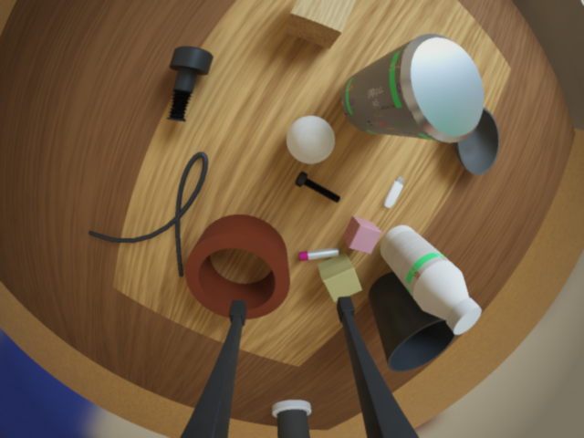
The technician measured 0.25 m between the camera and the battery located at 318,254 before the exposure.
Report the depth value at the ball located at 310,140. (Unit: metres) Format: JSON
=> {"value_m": 0.174}
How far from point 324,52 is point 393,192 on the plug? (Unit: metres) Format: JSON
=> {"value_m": 0.162}
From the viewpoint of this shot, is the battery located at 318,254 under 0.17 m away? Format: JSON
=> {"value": false}
